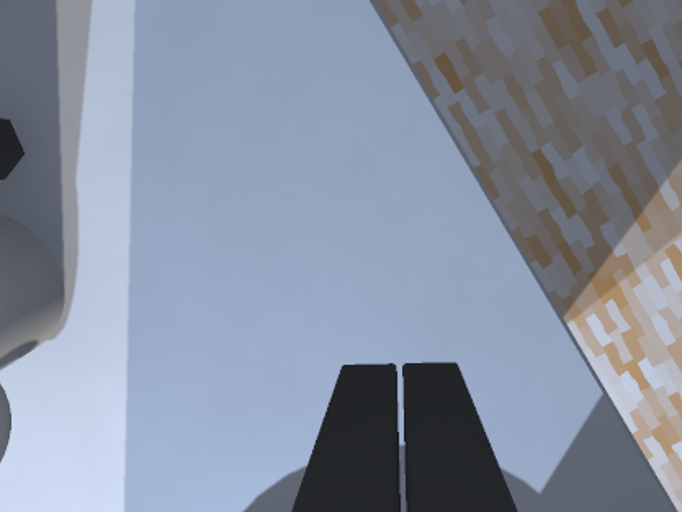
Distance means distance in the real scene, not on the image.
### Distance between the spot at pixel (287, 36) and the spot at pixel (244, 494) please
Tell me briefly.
It comes to 215 mm.

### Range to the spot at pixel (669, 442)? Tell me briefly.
979 mm or so.

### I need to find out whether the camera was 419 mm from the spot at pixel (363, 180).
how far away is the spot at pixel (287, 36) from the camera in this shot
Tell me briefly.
Somewhere near 199 mm.

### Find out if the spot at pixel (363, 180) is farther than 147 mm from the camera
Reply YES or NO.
YES

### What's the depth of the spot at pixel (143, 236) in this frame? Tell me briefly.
I'd estimate 228 mm.

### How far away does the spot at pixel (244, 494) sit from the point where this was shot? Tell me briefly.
258 mm from the camera.

